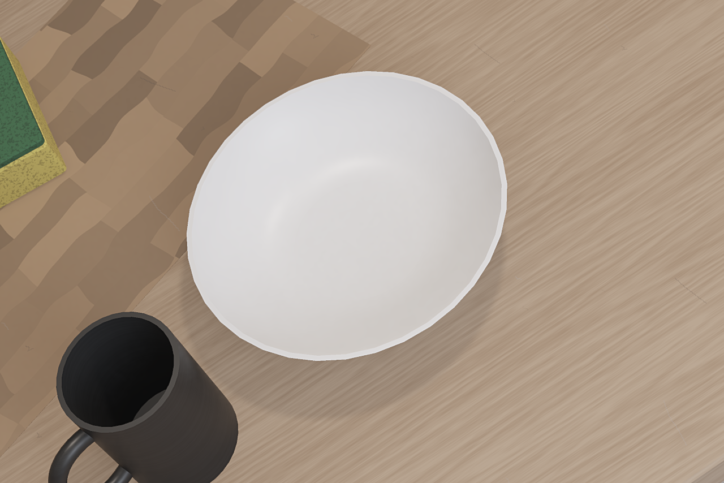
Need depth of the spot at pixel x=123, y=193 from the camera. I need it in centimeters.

98.8

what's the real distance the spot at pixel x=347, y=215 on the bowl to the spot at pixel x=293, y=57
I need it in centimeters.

12.8

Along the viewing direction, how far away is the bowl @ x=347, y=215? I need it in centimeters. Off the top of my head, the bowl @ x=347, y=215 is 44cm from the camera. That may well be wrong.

93.2

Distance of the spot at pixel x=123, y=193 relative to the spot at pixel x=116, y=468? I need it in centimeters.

19.5

